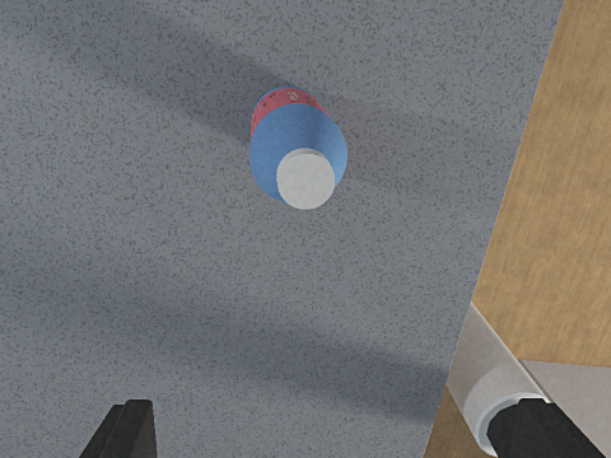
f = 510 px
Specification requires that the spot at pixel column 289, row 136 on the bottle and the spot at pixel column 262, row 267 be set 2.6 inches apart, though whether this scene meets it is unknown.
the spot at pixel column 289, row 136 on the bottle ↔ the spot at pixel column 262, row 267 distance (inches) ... 8.4
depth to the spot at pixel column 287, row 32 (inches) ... 15.8
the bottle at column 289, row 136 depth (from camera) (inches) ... 11.2
